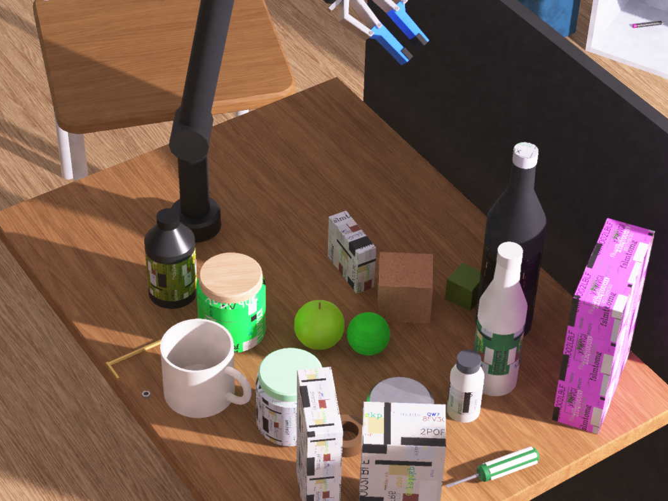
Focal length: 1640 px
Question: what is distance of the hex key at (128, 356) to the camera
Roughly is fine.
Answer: 2.2 m

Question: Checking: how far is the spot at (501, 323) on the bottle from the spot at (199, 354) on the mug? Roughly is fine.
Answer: 0.4 m

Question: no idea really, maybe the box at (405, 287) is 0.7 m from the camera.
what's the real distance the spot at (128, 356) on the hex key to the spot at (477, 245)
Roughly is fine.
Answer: 0.5 m

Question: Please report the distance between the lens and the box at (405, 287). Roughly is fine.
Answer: 2.2 m

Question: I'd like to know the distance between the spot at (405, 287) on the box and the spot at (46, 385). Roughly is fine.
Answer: 1.1 m

